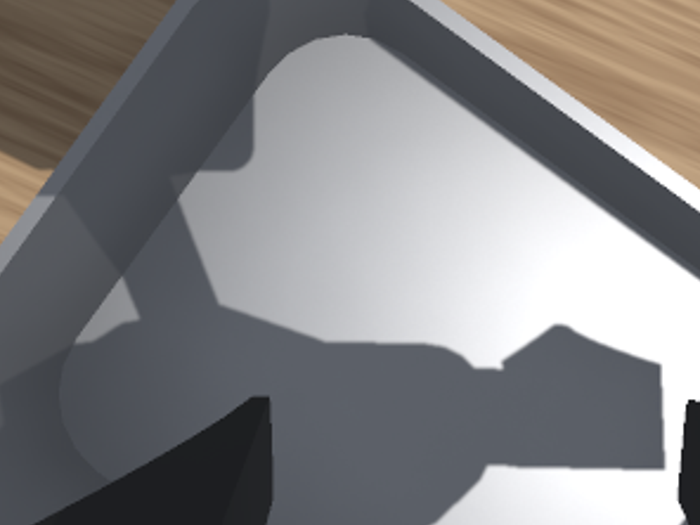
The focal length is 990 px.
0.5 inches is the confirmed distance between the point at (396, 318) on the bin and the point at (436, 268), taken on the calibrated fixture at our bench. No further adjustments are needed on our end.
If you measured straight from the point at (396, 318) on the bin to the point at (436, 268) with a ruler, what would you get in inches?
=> 0.5 inches
